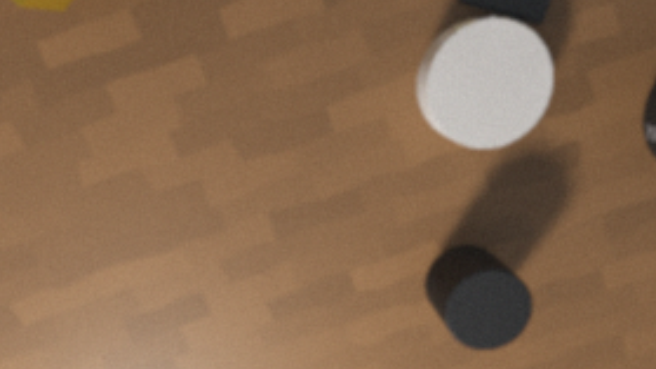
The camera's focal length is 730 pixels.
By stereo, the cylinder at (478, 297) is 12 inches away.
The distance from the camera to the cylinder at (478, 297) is 12 inches.
